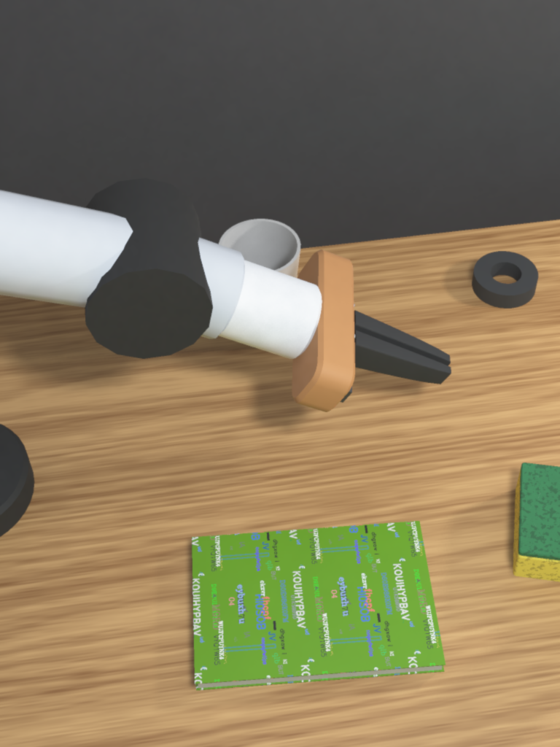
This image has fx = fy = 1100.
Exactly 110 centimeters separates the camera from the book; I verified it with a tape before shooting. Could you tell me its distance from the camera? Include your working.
Distance ≈ 110.0 cm, as given
Answer: 110.0 cm
